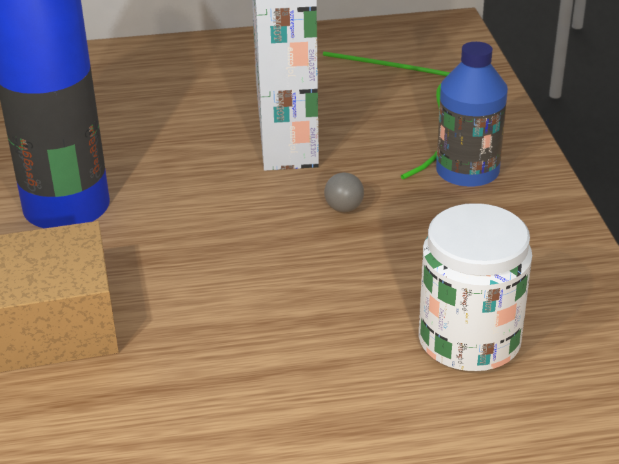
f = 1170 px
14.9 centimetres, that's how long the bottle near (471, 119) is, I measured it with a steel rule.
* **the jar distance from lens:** 93.1 centimetres
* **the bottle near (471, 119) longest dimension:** 14.9 centimetres
